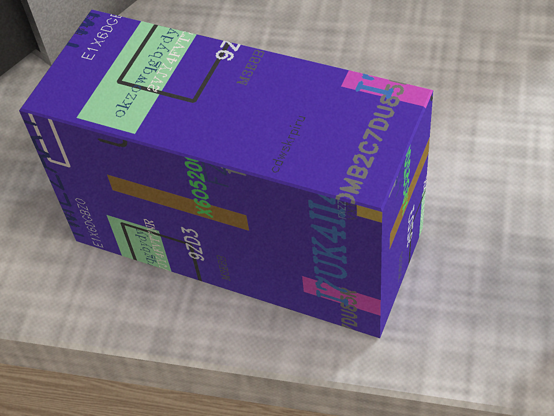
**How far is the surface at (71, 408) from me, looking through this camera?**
About 142.2 cm.

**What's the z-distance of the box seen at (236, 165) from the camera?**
About 33.9 cm.

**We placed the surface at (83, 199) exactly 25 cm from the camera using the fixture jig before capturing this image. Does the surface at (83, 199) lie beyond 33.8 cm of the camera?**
No.

